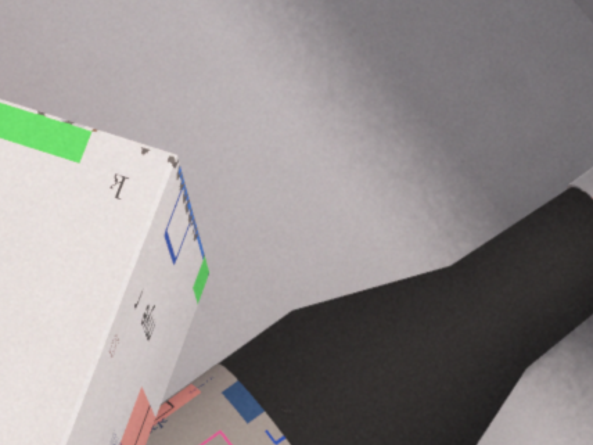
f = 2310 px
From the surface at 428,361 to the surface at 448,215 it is 7.6 centimetres.
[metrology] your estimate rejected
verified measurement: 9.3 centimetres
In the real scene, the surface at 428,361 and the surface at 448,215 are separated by 9.3 centimetres, point to point.
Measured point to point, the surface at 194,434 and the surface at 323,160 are 13.2 centimetres apart.
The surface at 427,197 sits 75.5 centimetres from the camera.
